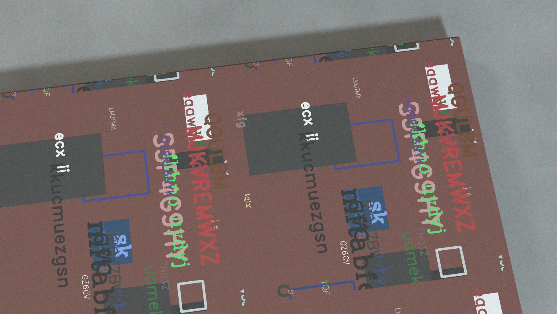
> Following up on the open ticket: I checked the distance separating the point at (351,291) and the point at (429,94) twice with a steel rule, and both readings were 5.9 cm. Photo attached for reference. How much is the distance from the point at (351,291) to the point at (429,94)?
According to the information above, 5.9 cm.
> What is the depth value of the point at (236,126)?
The depth is 34.4 cm.
